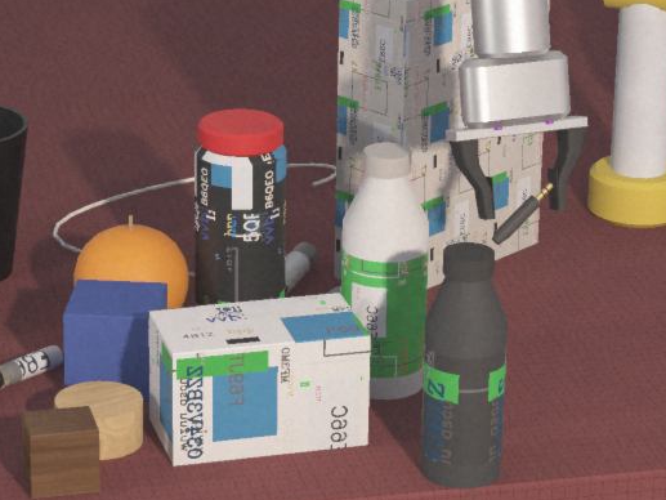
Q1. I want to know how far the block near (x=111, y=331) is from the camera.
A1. 171 centimetres

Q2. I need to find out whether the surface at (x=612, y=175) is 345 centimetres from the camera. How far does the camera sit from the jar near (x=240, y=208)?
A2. 179 centimetres

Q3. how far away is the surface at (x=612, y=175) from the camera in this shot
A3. 202 centimetres

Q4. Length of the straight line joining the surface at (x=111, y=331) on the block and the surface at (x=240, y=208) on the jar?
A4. 14 centimetres

